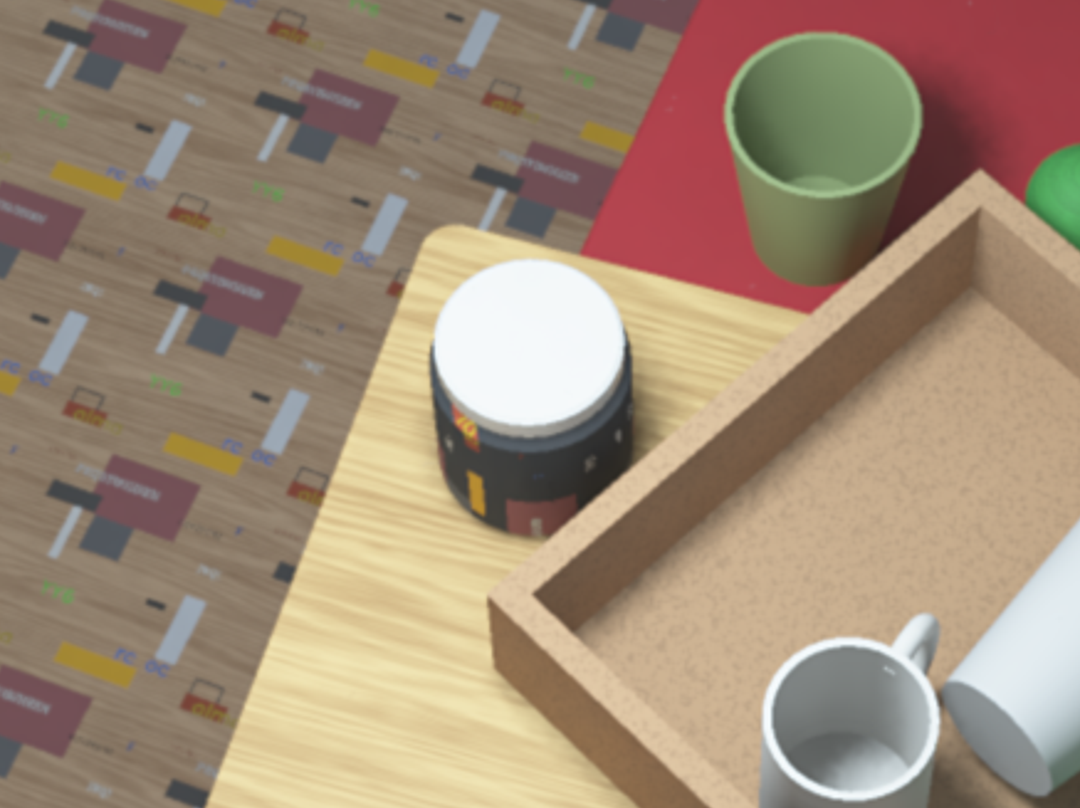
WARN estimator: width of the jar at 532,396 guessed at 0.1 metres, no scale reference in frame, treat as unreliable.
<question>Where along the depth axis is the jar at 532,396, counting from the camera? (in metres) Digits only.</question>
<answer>1.63</answer>
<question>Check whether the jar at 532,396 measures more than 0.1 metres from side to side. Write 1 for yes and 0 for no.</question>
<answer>0</answer>
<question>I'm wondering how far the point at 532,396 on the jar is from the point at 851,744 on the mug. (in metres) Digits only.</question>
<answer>0.2</answer>
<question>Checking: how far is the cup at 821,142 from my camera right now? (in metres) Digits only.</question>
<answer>1.78</answer>
